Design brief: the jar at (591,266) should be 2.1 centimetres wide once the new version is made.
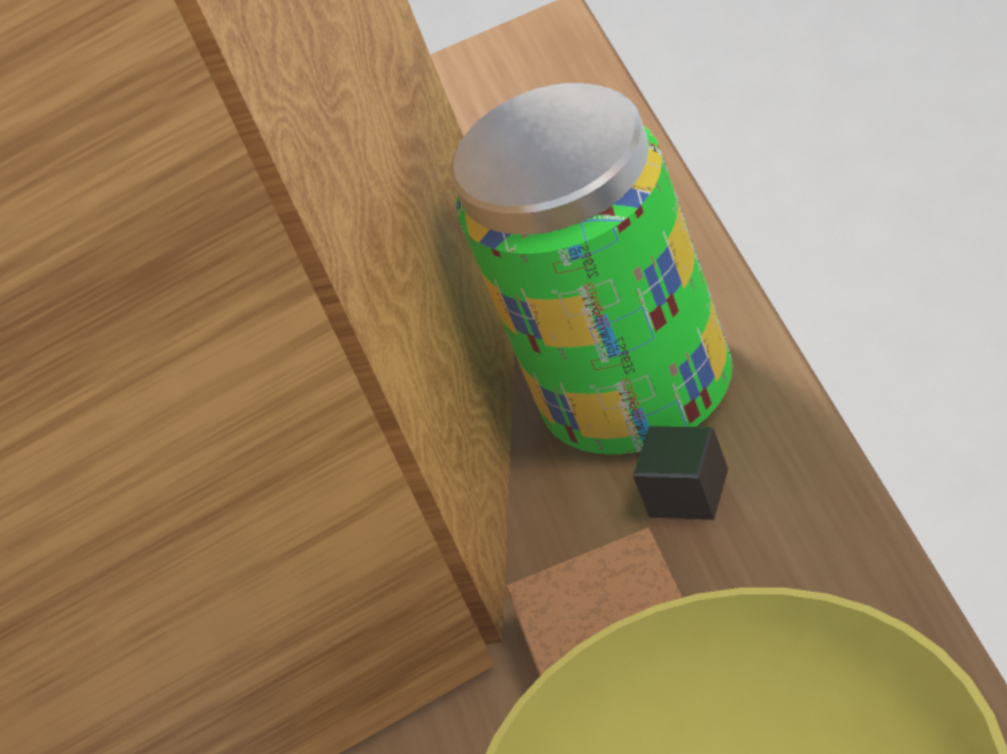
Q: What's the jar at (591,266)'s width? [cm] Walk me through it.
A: Depth ≈ 88.4 cm
Opposite edges: (495, 308), (686, 227)
Size in pixels = √((686 − 495)² + (308 − 227)²) = 207 px
Focal length ≈ 2210 px
Physical size = depth × size in pixels ÷ focal length = 88.4 × 207 ÷ 2210 = 8.3 cm
